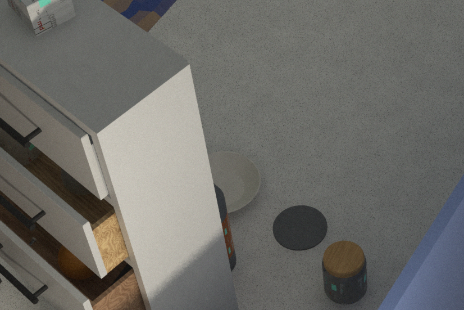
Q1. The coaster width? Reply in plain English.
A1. Maybe 0.1 m.

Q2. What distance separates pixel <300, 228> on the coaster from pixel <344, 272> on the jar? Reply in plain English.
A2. It's about 0.21 m.

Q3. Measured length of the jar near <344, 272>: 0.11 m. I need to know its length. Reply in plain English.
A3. You said it's 0.11 m.

